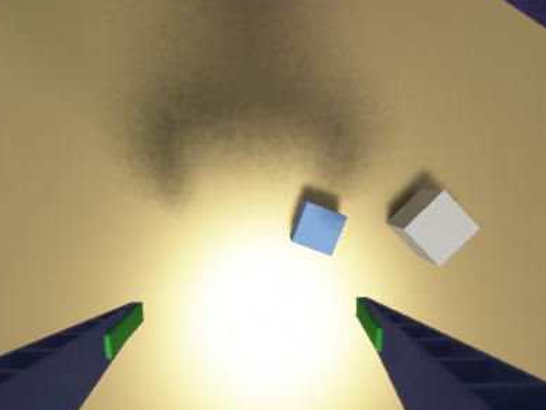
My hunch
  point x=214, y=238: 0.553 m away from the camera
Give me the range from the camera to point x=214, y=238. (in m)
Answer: 0.245 m
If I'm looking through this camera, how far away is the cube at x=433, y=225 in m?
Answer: 0.213 m
